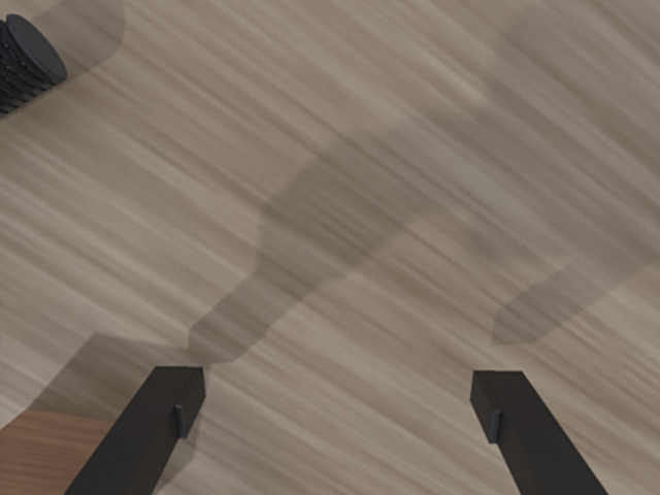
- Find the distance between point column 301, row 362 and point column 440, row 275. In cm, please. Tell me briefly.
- approx 4.7 cm
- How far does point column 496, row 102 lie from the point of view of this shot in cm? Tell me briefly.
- Estimated at 11.6 cm.
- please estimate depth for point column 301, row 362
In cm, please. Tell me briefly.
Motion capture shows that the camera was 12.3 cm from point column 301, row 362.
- 12.3 cm, as you mentioned.
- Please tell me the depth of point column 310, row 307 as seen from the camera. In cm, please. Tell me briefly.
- The camera is 12.1 cm from point column 310, row 307.
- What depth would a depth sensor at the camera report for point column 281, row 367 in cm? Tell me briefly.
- 12.3 cm.
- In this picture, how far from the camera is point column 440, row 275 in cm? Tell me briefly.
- 12.2 cm.
